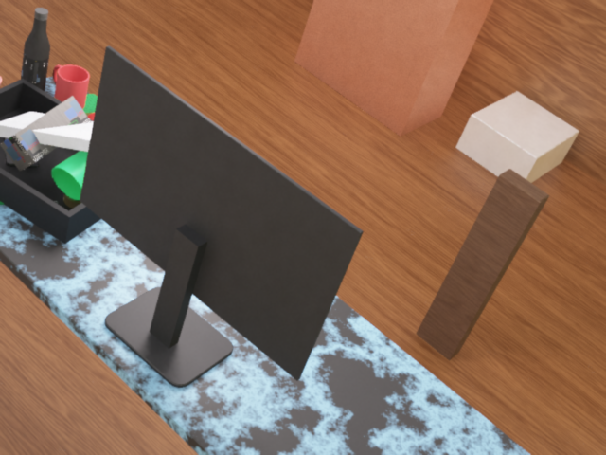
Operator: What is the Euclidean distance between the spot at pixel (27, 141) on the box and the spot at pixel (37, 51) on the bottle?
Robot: 34 cm
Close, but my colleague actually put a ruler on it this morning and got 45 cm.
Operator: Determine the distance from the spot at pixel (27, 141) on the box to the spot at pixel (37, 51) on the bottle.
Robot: 45 cm
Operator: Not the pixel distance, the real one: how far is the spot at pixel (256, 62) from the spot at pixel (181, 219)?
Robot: 397 cm
